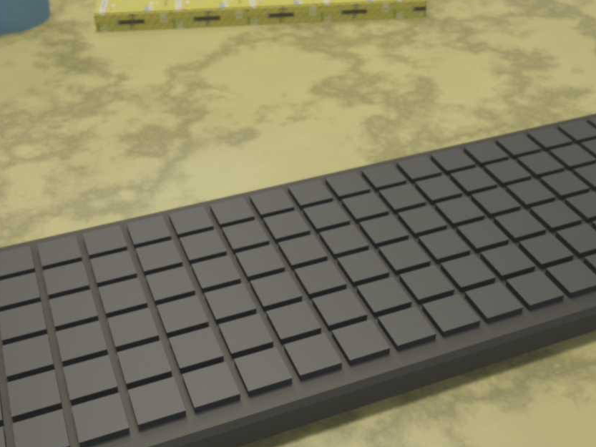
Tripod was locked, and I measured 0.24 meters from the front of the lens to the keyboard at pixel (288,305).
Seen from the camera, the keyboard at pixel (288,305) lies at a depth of 0.24 meters.
